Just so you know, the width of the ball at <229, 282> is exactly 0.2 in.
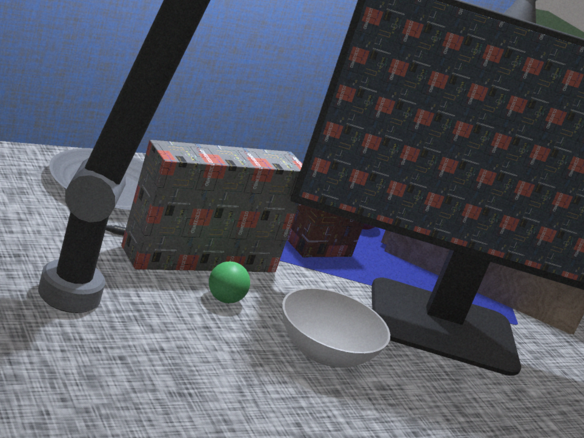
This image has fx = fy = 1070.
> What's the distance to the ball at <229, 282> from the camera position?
4.7 ft
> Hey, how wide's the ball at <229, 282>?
About 0.2 ft, going by the photo. Is 0.2 in a typo?
